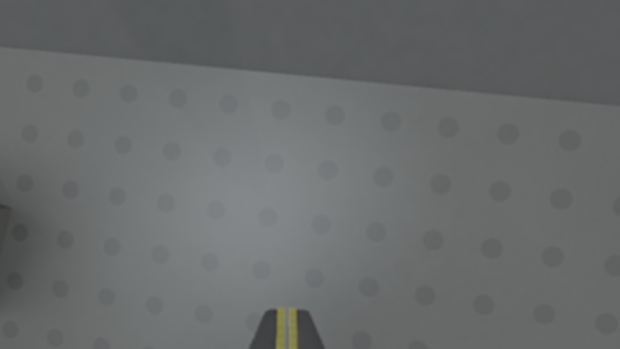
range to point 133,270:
133mm.
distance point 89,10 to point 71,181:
46mm.
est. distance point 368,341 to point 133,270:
64mm.
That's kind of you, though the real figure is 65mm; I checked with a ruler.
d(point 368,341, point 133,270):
65mm.
